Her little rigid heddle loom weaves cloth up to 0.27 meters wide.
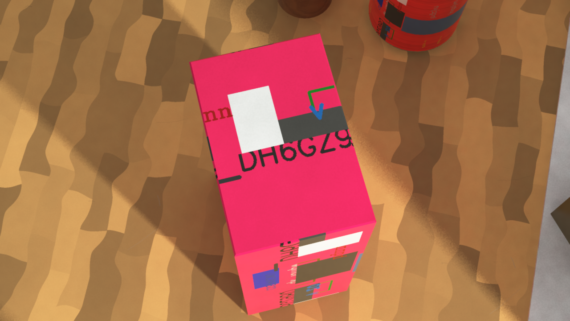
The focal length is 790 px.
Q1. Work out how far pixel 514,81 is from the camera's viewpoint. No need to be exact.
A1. Estimated at 0.56 meters.

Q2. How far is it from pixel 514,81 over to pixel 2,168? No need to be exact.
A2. Estimated: 0.36 meters.

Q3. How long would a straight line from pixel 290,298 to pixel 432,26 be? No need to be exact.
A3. Somewhere around 0.21 meters.

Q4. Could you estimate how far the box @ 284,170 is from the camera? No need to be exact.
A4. The camera is 0.36 meters from the box @ 284,170.

